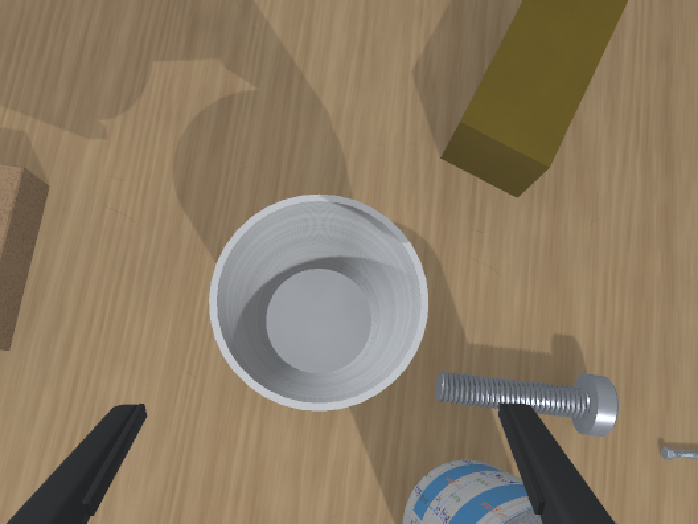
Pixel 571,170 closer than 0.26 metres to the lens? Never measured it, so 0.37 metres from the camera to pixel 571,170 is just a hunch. No.
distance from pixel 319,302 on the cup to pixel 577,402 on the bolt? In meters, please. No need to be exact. 0.14 metres.
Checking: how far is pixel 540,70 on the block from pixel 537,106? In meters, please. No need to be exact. 0.02 metres.
